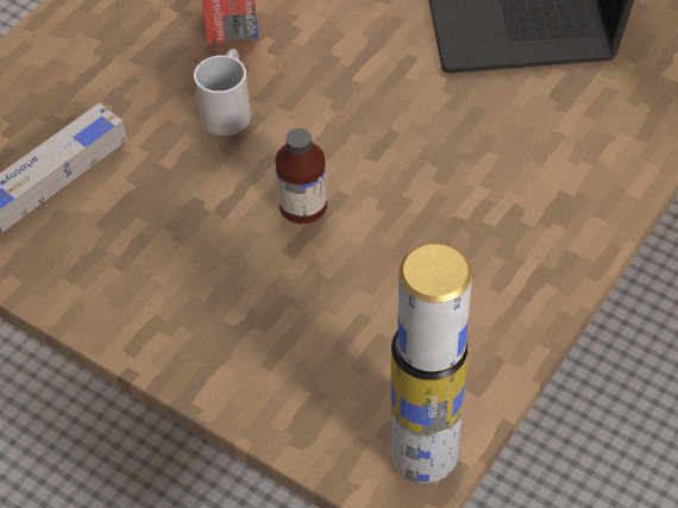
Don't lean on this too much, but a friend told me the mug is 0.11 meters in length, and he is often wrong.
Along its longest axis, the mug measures 0.1 meters.
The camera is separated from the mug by 1.77 meters.
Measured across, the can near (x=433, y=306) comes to 0.06 meters.
